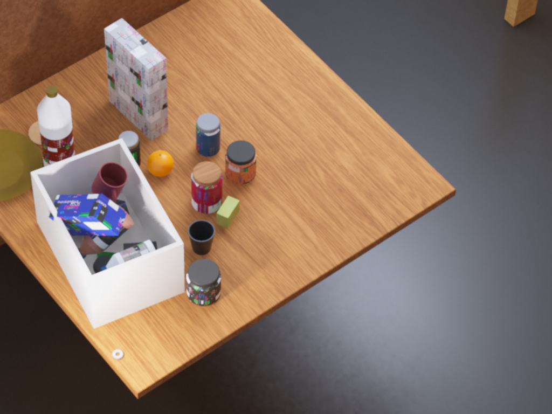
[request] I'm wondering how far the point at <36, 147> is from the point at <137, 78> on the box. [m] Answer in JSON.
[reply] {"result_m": 0.36}
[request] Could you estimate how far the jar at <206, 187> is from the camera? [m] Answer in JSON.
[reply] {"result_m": 4.8}
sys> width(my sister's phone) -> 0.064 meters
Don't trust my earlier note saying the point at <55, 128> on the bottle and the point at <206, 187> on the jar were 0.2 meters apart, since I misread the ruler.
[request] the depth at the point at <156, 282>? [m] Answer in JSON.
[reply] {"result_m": 4.64}
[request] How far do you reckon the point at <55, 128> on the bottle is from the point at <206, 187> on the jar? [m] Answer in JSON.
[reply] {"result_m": 0.43}
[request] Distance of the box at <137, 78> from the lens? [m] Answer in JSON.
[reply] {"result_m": 4.89}
